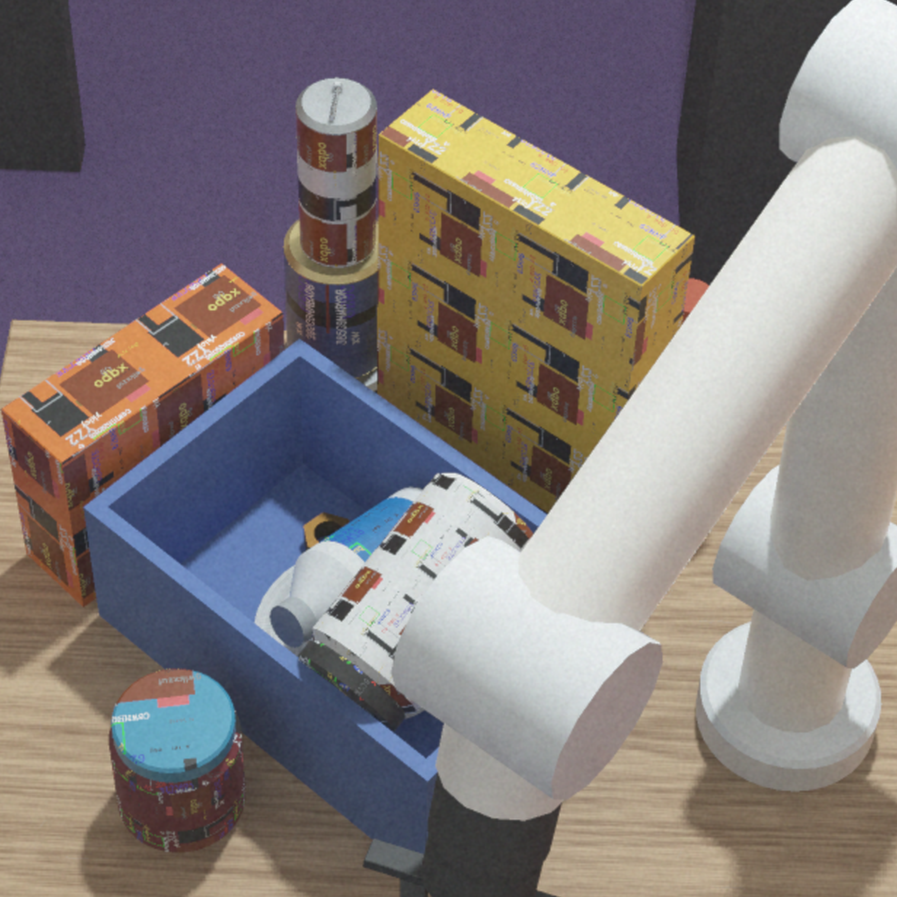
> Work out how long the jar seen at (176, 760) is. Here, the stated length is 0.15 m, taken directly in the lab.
0.15 m
